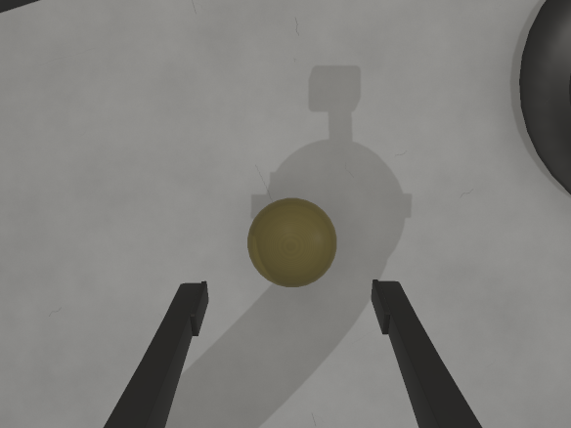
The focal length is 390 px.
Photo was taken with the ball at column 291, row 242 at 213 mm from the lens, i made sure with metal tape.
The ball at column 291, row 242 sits 213 mm from the camera.
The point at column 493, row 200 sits 263 mm from the camera.
